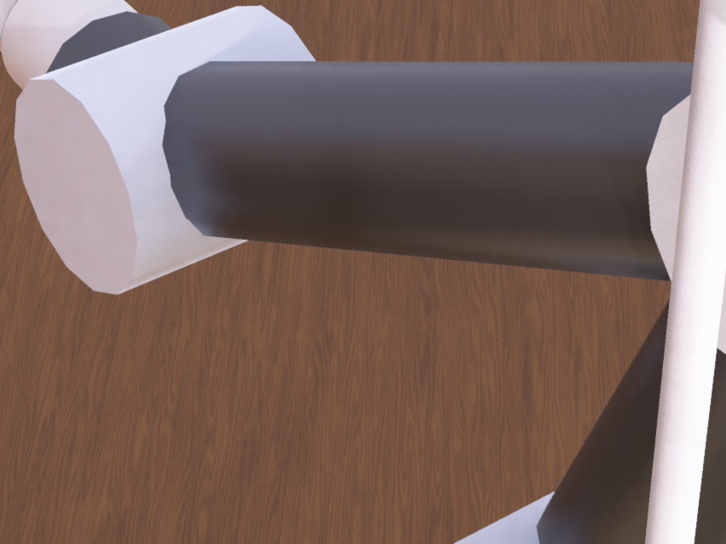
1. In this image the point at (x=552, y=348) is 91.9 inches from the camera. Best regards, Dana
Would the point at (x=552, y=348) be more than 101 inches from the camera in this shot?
No
